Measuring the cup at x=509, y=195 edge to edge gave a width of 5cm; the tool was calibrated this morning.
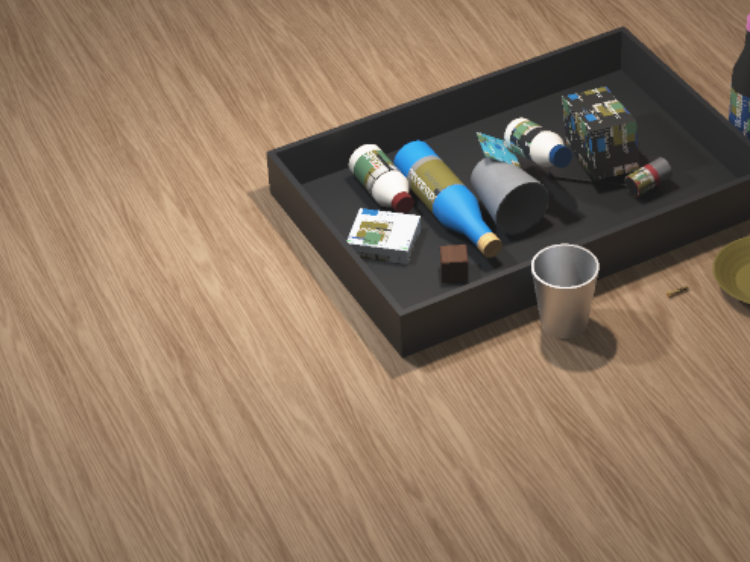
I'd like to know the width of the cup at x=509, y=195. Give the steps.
Real size ≈ 5.0 cm (as stated)
There's nothing to calculate: the width is 5.0 cm.
